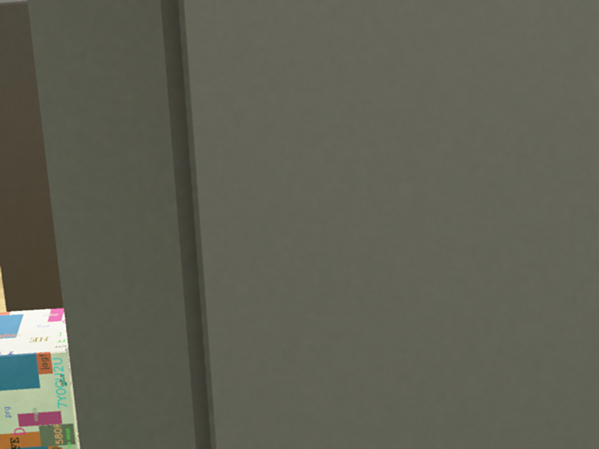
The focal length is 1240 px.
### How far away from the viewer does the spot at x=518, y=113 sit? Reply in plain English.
27.3 cm, roughly.

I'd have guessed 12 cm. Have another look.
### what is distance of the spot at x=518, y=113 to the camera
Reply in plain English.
The depth is 27.3 cm.

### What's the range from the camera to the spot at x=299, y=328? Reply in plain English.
About 27.2 cm.

